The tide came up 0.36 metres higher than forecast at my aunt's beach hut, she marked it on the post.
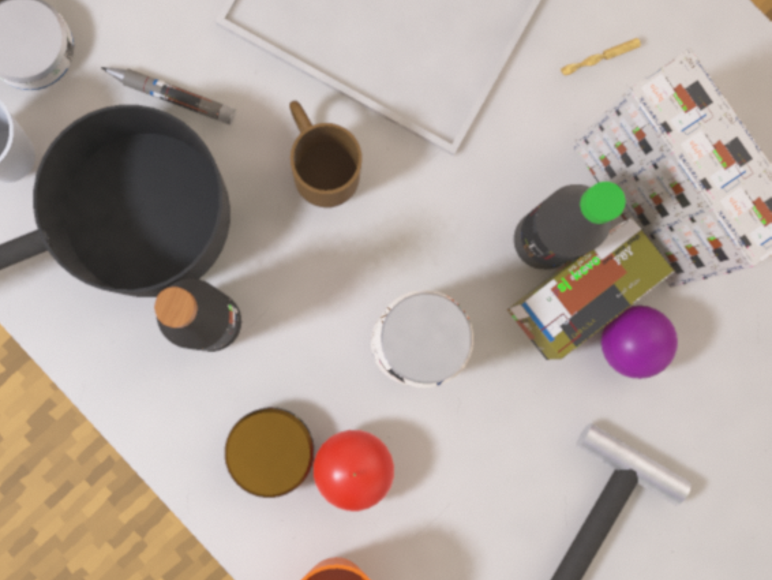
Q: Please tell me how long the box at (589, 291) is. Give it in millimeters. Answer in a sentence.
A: The longest visible dimension of the box at (589, 291) is 140 mm.
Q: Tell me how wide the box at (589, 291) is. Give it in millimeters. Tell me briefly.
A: The true width of the box at (589, 291) is 64 mm.
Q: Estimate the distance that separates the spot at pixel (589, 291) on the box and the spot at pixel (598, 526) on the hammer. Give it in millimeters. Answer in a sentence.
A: In the real scene, the spot at pixel (589, 291) on the box and the spot at pixel (598, 526) on the hammer are separated by 225 mm, point to point.
